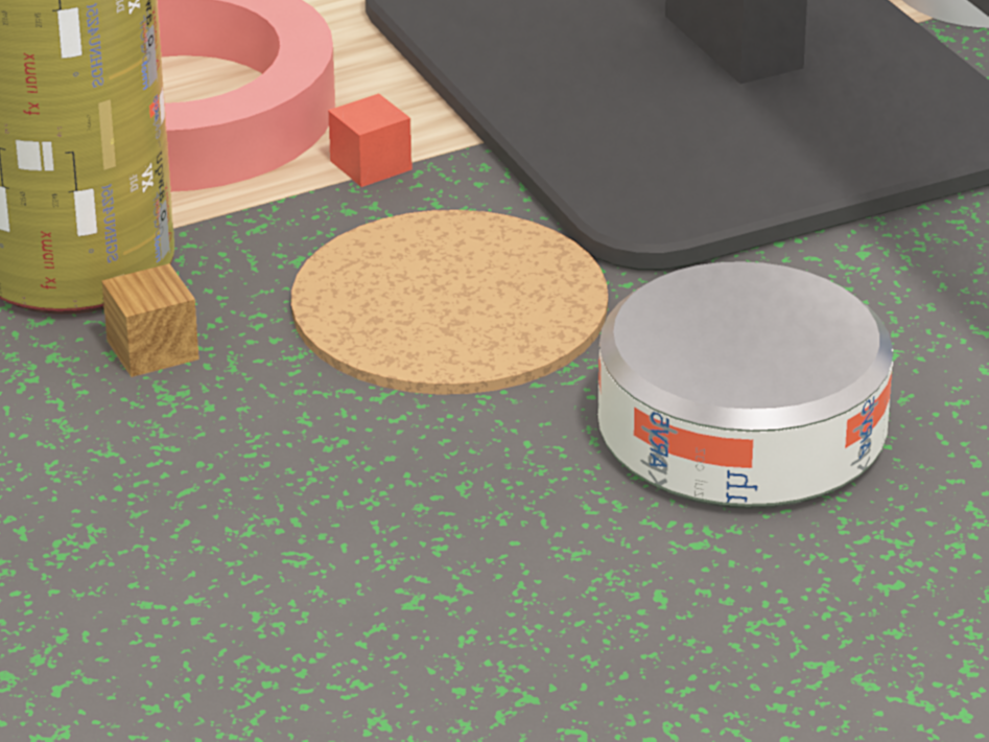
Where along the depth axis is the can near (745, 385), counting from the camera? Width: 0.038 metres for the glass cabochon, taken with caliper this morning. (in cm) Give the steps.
True span ≈ 8.3 cm
Edges: (598, 385), (890, 385)
Span in the image = 890 − 598 = 292 px
Focal length ≈ 3220 px
Distance = focal length × true span ÷ span in the image = 3220 × 8.3 ÷ 292 = 91.5 cm
